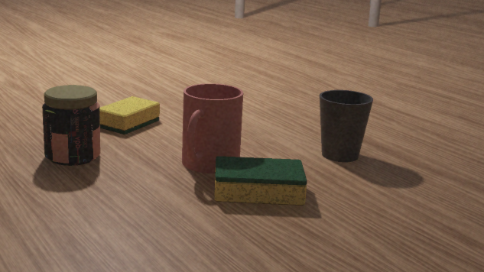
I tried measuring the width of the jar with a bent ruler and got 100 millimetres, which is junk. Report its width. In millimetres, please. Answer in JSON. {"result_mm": 76}
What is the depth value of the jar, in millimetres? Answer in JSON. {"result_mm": 923}
